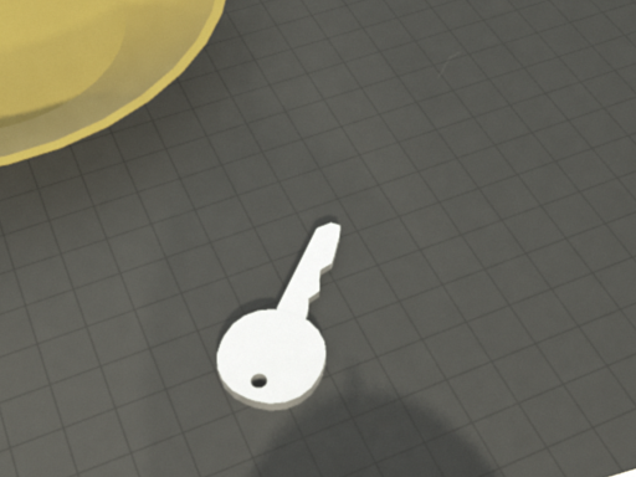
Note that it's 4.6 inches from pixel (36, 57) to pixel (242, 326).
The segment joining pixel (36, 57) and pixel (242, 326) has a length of 4.6 inches.
